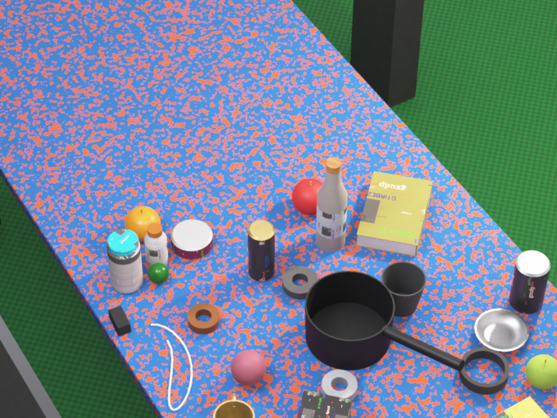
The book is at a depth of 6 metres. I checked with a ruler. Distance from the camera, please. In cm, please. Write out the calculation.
Depth: about 600.0 cm (given)
No estimate is needed, so the answer is 600.0 cm.
